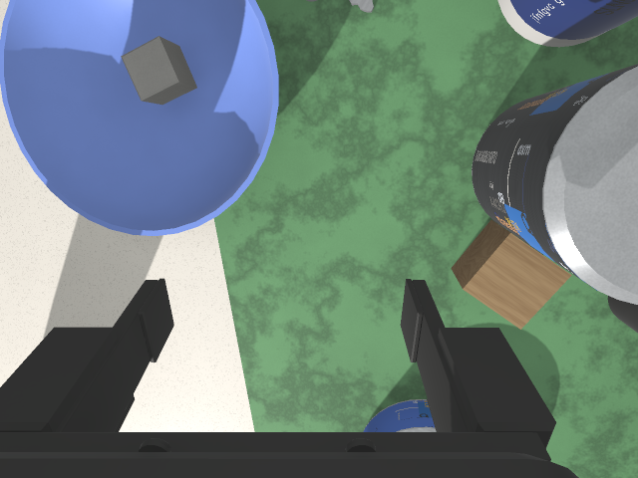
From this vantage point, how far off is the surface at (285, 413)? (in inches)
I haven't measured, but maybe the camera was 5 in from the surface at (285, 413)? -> The depth is 10.9 in.
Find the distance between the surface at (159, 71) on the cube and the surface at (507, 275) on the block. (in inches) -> Around 8.1 in.
